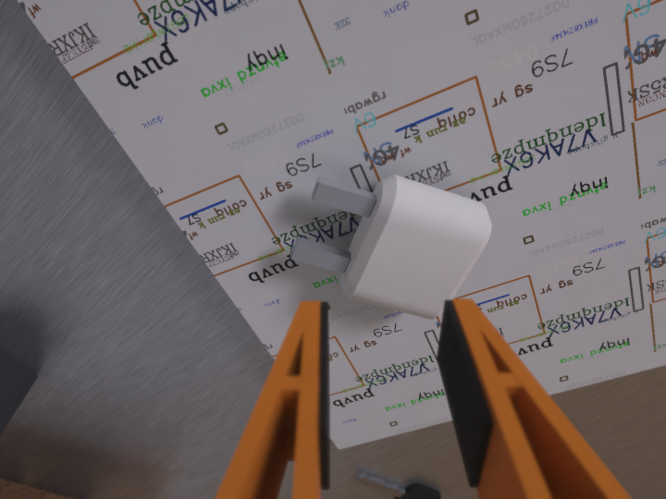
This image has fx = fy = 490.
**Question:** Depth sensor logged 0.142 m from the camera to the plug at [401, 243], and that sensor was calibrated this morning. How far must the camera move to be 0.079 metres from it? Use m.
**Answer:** 0.063 metres

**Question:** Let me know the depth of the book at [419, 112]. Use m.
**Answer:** 0.14 metres

